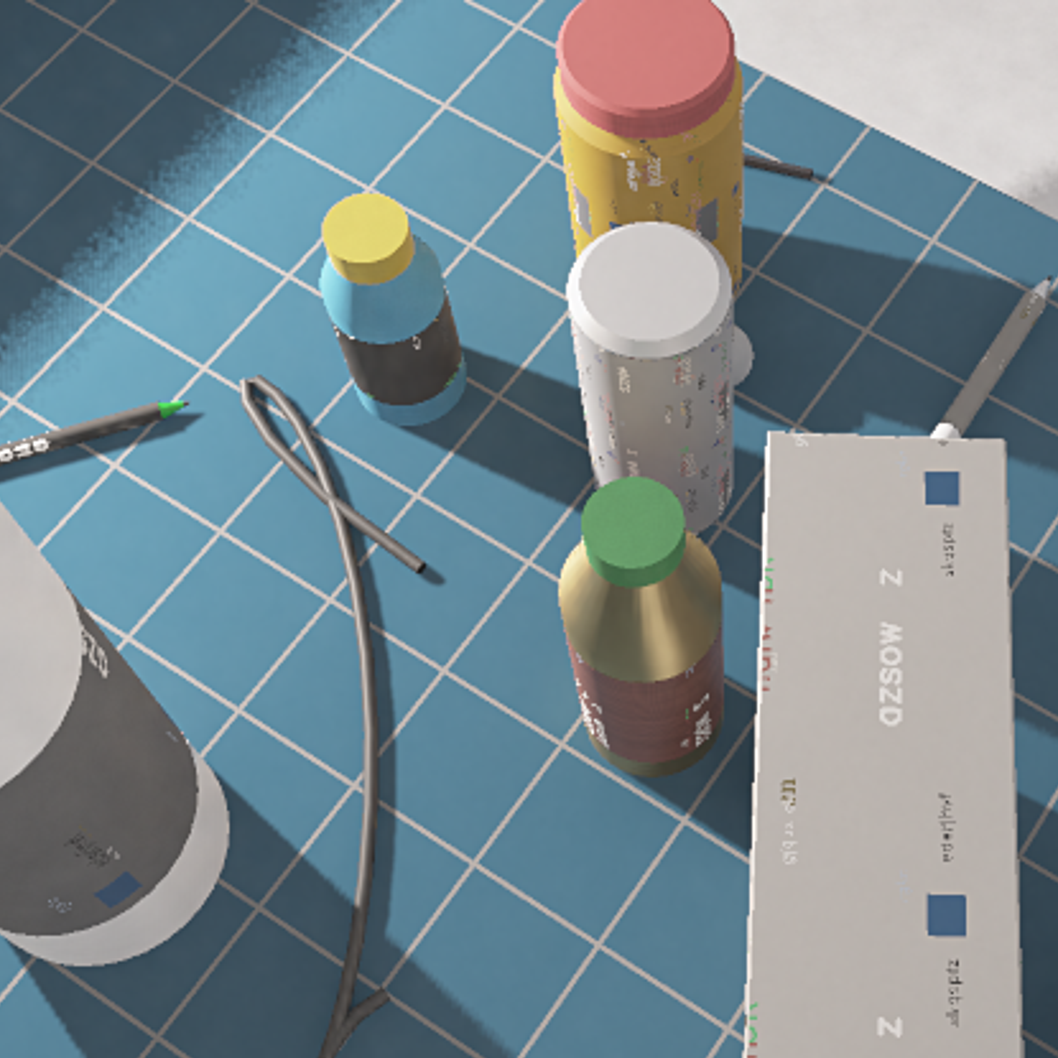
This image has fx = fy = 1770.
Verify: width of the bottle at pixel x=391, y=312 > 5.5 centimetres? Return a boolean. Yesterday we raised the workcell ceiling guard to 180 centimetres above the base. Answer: false
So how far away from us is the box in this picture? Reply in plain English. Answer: Approximately 40.2 centimetres.
